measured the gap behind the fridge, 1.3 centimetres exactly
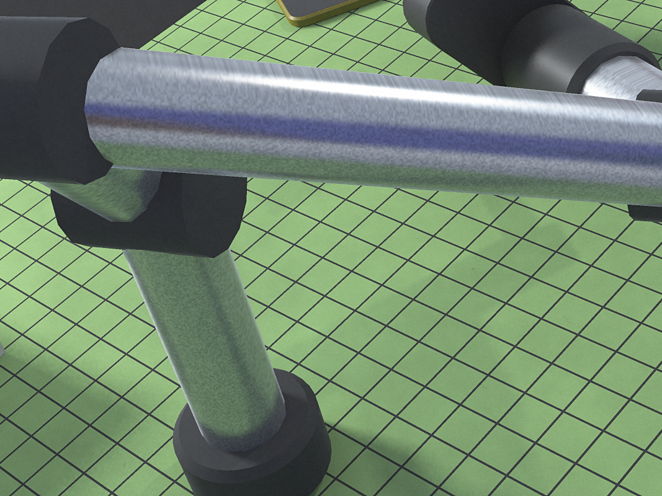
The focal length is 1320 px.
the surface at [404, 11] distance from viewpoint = 62.1 centimetres
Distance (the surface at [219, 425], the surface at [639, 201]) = 20.4 centimetres
